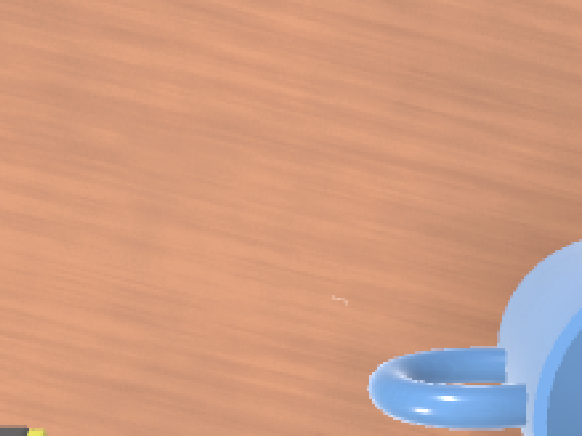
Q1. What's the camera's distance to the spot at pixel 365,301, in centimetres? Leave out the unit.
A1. 27.2

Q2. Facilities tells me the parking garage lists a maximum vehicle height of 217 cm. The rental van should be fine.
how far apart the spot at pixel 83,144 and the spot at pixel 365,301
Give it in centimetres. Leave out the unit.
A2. 9.5

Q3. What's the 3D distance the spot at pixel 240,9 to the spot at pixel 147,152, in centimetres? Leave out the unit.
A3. 5

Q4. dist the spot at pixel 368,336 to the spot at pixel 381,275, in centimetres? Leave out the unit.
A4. 1.9

